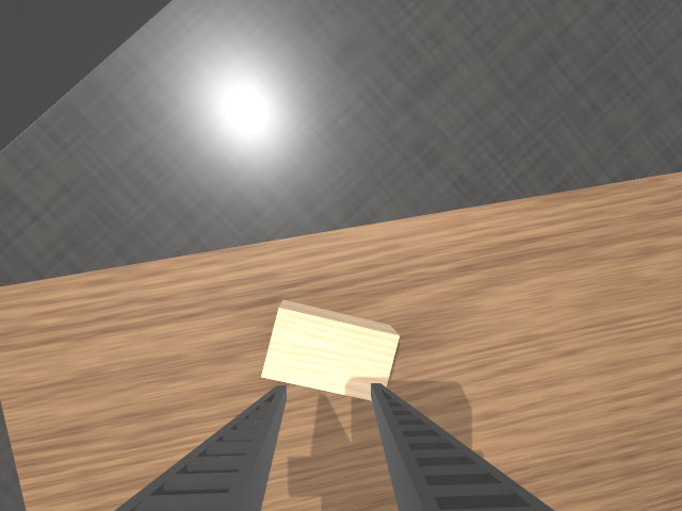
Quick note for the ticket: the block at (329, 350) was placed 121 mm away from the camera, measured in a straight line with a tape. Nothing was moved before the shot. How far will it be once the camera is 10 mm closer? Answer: 111 mm.
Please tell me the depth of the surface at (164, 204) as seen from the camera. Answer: 131 mm.
